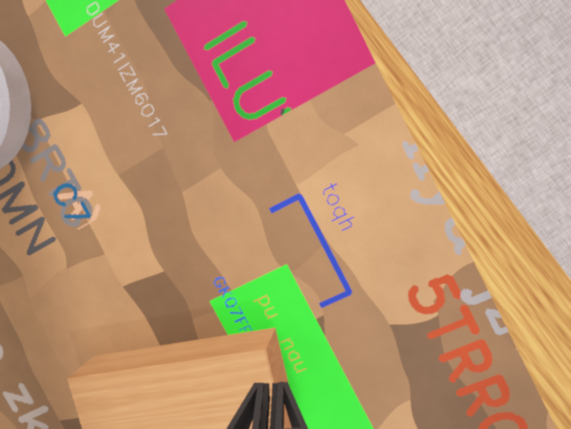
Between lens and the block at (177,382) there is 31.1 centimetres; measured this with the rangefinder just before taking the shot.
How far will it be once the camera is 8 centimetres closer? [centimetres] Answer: 23.1 centimetres
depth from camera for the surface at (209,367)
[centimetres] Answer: 30.5 centimetres
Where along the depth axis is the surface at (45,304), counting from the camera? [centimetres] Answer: 36.1 centimetres
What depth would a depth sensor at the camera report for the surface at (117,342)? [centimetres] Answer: 35.6 centimetres
